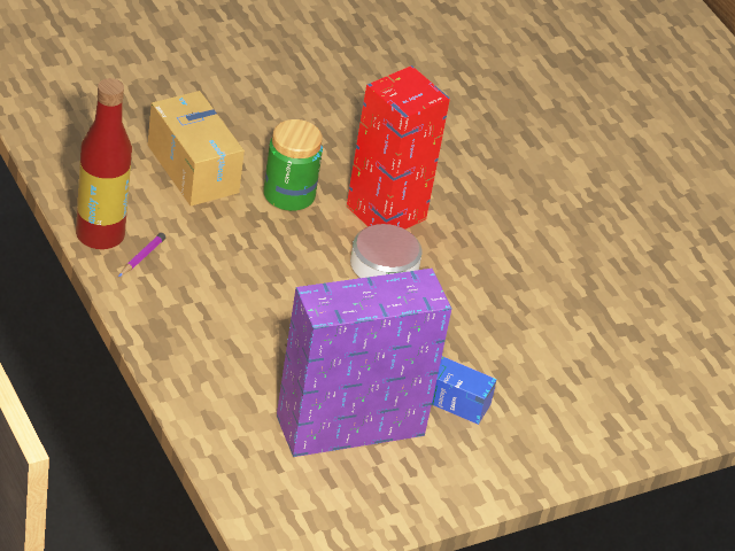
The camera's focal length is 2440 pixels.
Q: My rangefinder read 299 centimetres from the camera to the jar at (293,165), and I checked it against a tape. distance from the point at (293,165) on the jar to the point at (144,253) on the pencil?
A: Straight line: 21 centimetres.
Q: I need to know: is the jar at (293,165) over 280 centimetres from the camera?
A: Yep.
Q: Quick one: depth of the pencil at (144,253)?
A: It's 295 centimetres away.
